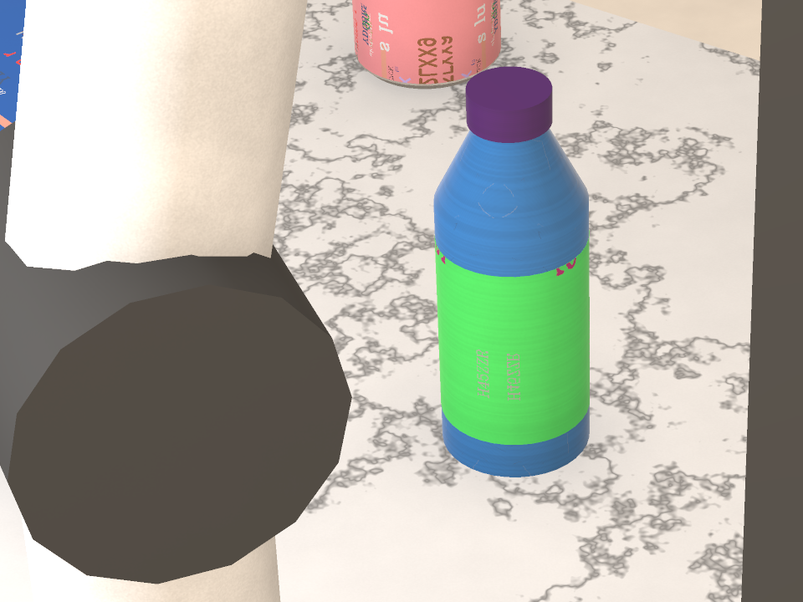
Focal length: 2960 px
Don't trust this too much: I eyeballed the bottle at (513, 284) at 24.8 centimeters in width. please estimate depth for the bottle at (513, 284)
103.4 centimeters
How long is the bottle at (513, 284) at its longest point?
15.5 centimeters
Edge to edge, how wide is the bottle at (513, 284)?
5.4 centimeters
